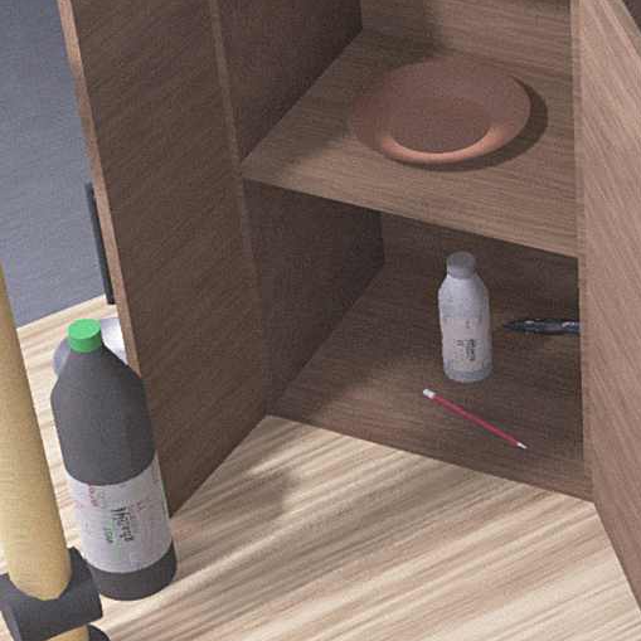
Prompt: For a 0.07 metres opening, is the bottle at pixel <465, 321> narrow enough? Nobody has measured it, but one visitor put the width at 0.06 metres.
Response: yes

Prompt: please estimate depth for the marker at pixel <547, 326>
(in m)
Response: 2.63 metres

